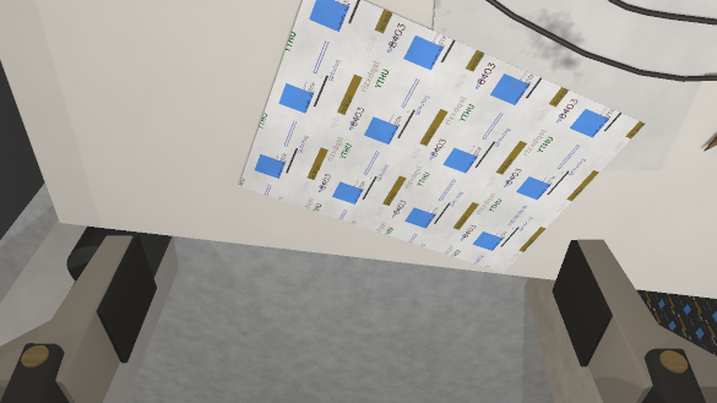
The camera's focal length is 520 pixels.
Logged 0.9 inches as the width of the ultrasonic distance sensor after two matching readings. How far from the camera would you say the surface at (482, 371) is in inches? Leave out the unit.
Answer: 93.9
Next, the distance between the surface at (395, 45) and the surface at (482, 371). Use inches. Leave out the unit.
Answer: 88.7
